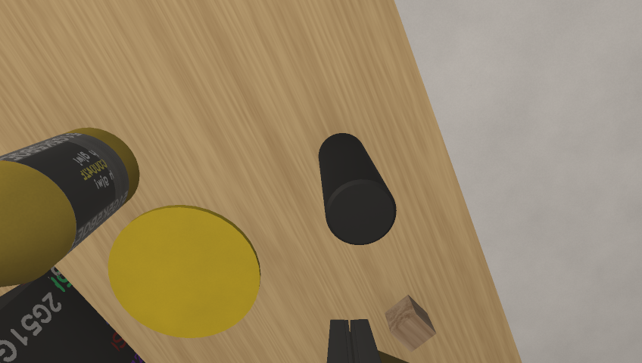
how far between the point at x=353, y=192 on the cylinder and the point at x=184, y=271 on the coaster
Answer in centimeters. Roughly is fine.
15
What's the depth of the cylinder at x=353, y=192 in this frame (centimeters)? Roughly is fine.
15
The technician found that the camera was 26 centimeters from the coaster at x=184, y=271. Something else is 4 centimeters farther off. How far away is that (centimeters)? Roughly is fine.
30
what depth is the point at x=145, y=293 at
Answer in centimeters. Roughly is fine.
26
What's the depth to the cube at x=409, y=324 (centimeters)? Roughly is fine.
26
